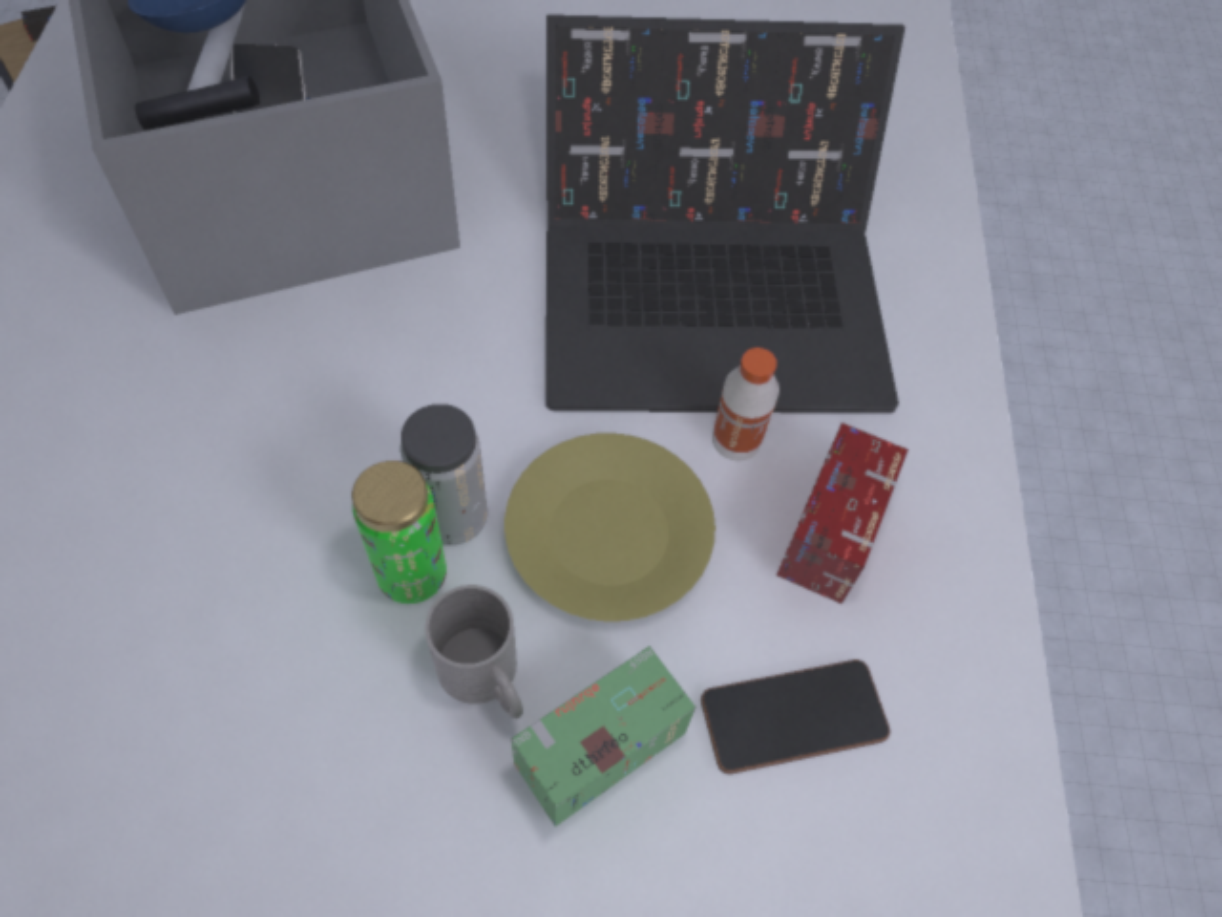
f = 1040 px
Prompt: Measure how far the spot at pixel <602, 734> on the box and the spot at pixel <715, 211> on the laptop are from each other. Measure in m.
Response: 0.597 m

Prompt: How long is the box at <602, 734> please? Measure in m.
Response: 0.134 m

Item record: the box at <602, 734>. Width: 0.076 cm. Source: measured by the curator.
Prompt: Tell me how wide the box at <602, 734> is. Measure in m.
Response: Roughly 0.076 m. The 0.076 cm figure must have the wrong number or unit.

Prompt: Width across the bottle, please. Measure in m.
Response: 0.044 m

